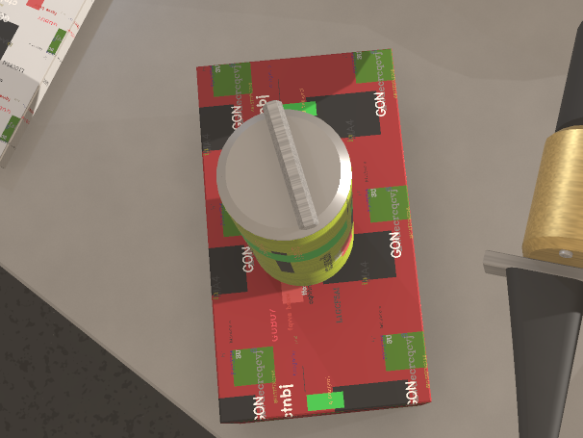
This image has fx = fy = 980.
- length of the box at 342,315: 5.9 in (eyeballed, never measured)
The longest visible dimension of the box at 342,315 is 7.5 in.
